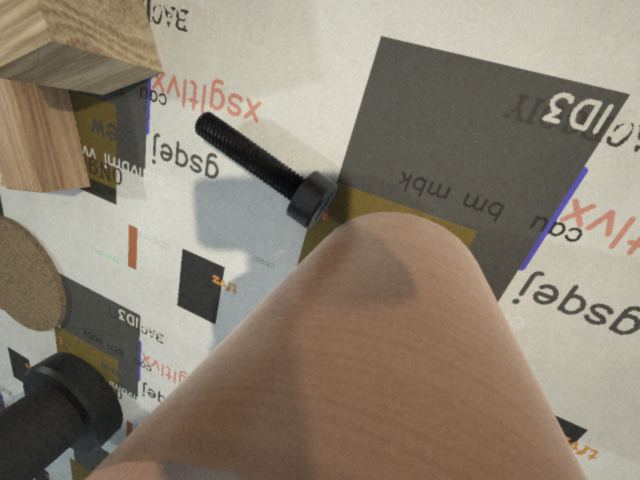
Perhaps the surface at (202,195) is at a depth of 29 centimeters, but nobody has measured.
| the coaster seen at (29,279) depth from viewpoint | 22.1 centimeters |
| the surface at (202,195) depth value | 15.2 centimeters |
